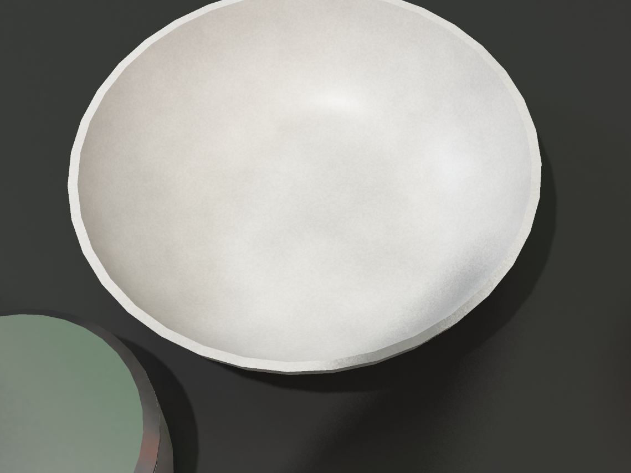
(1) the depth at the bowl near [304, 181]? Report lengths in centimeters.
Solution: 40.2 cm.
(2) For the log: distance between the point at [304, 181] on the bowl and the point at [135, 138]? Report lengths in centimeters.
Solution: 5.9 cm.
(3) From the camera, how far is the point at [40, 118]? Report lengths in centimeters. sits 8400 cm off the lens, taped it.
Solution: Roughly 42.6 cm. The 8400 cm figure must have the wrong number or unit.
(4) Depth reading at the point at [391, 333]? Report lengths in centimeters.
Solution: 35.6 cm.
